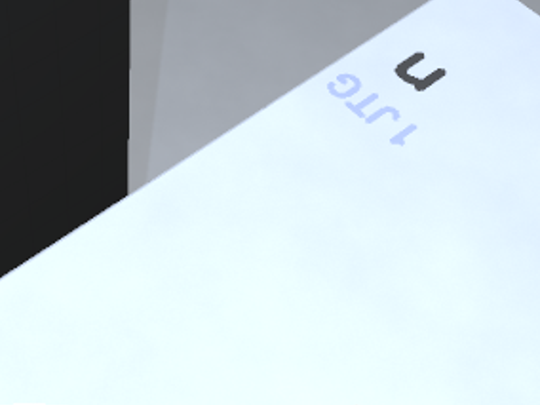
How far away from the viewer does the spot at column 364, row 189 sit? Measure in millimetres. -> about 372 mm
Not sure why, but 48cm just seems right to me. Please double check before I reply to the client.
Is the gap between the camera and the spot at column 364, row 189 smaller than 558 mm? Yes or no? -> yes
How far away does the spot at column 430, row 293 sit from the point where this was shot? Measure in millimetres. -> about 348 mm
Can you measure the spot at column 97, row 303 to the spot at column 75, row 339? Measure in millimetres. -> about 15 mm
